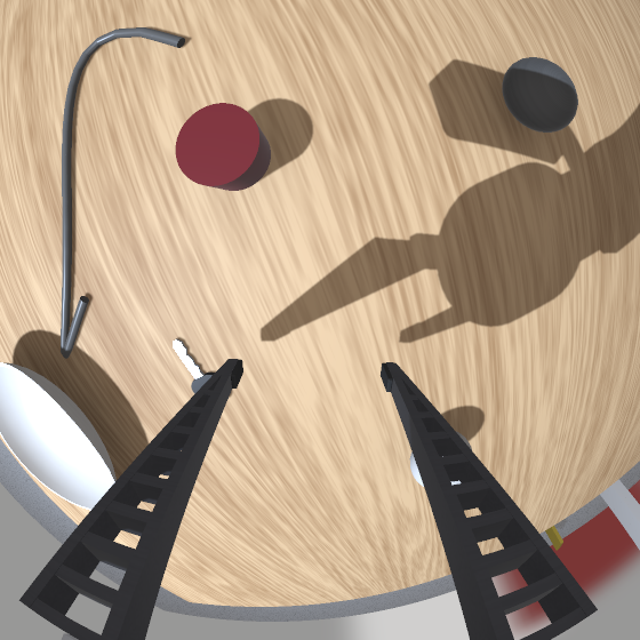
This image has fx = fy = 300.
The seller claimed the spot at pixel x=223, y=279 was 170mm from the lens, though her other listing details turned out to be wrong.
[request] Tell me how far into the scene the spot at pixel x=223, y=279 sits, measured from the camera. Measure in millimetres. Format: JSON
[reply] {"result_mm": 138}
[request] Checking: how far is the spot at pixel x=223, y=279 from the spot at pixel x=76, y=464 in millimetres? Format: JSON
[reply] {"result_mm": 230}
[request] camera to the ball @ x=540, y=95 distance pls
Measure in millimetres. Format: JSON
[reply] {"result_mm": 77}
